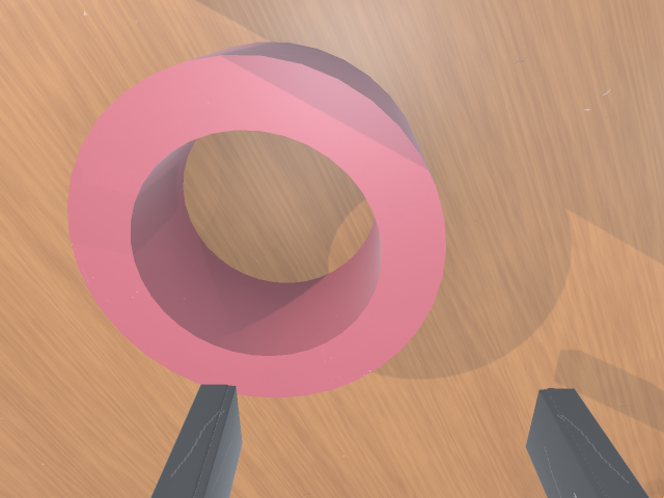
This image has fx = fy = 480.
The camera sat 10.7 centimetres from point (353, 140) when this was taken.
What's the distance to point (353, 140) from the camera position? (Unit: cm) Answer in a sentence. The depth is 10.7 centimetres.
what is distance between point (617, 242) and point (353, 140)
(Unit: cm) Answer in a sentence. It comes to 10.5 centimetres.
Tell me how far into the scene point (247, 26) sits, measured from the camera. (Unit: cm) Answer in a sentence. The depth is 13.5 centimetres.
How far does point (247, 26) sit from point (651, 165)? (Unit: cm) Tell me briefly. 12.6 centimetres
